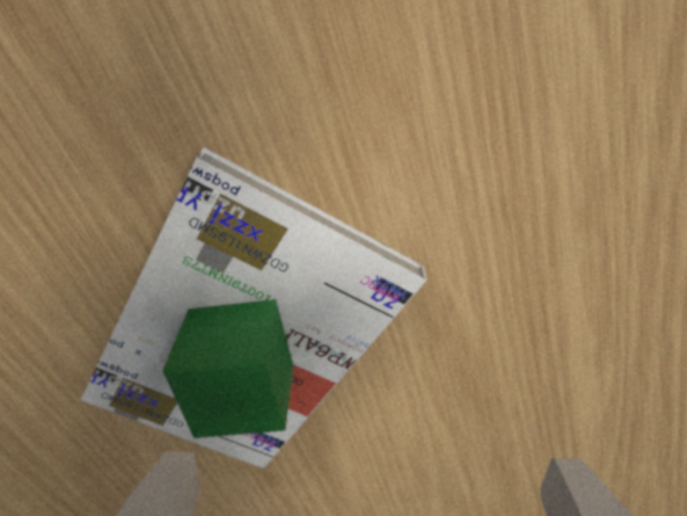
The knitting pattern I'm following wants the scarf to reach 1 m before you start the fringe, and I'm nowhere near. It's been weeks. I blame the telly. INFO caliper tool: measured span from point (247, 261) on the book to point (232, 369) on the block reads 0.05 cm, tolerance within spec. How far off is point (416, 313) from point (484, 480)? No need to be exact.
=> I'd say 0.16 m.
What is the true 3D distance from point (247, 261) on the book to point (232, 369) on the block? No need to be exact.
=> It looks closer to 0.05 m, so I'd double-check that 0.05 cm.
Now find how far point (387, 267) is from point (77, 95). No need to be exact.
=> Somewhere around 0.15 m.
